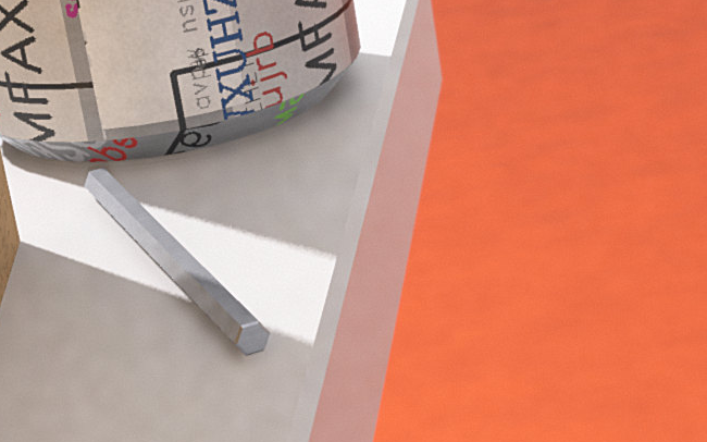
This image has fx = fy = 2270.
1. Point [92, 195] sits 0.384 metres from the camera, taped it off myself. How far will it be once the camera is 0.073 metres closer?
0.311 metres
